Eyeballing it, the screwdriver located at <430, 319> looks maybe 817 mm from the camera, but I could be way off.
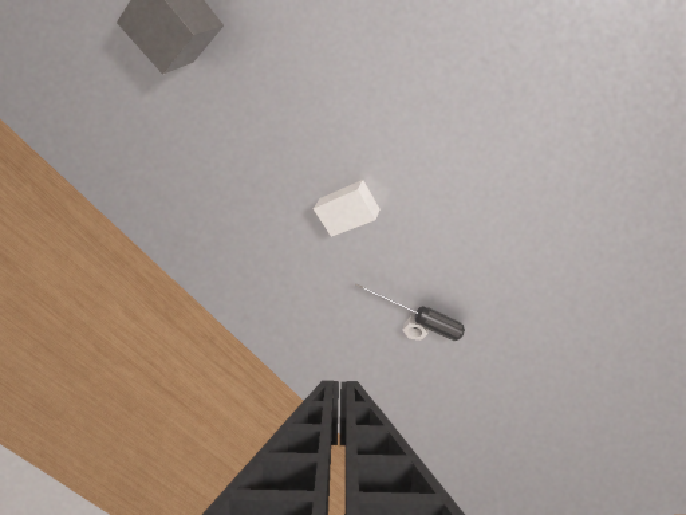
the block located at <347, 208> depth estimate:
411 mm
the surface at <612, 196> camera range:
358 mm
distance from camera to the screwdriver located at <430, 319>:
470 mm
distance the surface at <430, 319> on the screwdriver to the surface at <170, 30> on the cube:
370 mm
